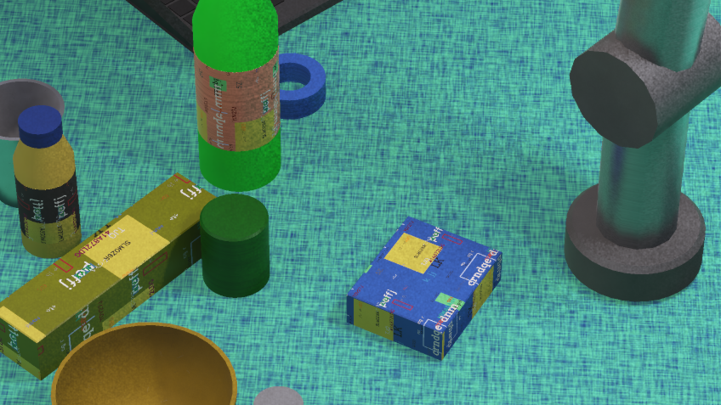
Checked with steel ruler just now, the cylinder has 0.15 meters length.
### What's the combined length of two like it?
0.3 meters

